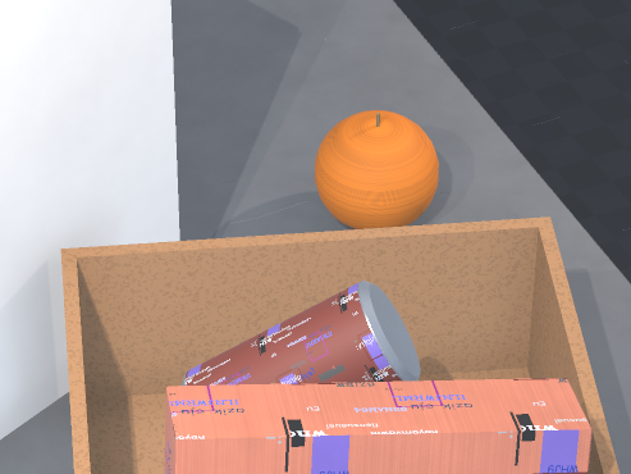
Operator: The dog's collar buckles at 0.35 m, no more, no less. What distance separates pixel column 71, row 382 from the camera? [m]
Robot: about 1.55 m
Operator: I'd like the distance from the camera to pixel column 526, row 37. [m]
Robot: about 3.07 m
